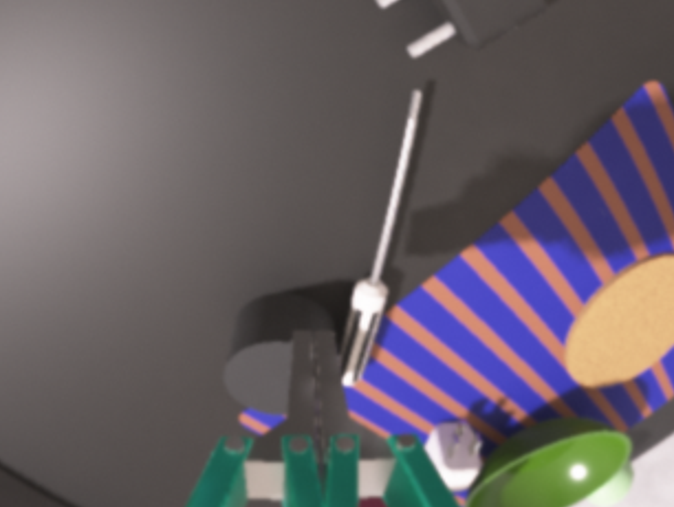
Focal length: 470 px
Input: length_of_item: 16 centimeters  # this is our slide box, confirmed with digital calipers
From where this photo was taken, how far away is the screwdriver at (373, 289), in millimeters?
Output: 187
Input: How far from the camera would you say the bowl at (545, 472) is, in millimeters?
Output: 294
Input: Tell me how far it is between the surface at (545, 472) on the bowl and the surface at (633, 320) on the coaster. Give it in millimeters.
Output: 142
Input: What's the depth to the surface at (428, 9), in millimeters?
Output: 140
